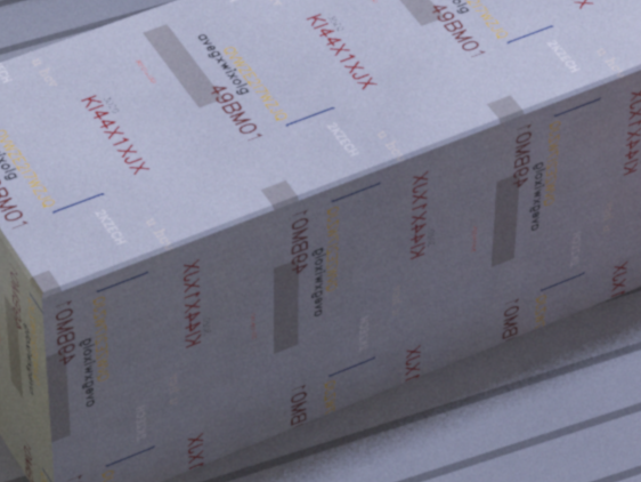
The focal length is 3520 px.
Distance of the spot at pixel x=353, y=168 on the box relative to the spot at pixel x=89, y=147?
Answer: I get 56 mm.
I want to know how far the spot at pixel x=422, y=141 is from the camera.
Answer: Depth: 754 mm.
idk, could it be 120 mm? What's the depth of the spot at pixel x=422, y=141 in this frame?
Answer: Close to 754 mm.
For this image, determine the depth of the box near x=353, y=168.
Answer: Roughly 748 mm from the viewpoint.
